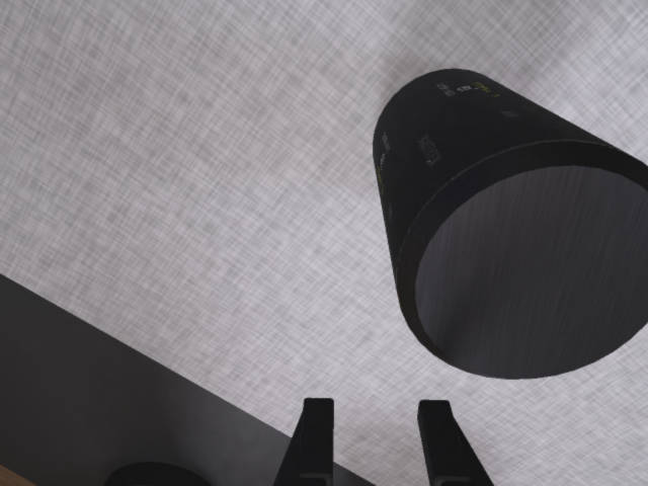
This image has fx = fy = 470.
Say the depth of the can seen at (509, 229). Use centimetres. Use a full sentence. The can seen at (509, 229) has a depth from the camera of 10.2 centimetres.
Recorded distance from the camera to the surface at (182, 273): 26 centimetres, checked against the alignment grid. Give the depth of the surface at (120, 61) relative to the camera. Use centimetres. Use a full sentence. The distance from the camera to the surface at (120, 61) is 20.9 centimetres.
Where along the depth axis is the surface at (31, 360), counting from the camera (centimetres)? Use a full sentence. Measured from the camera, the surface at (31, 360) is 29.6 centimetres away.
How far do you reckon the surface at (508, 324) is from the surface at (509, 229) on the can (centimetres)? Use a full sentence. The straight-line distance between the surface at (509, 229) on the can and the surface at (508, 324) is 2.7 centimetres.
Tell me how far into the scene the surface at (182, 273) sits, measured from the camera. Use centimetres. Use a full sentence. The depth of the surface at (182, 273) is 26 centimetres.
